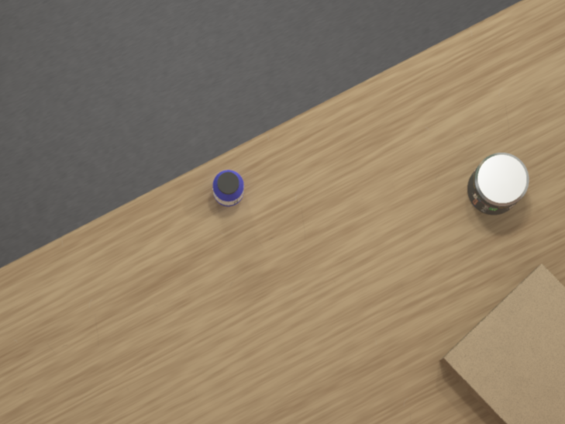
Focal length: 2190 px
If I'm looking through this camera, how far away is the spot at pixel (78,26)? Approximately 13 feet.
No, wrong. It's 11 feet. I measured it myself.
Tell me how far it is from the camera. 11 feet.
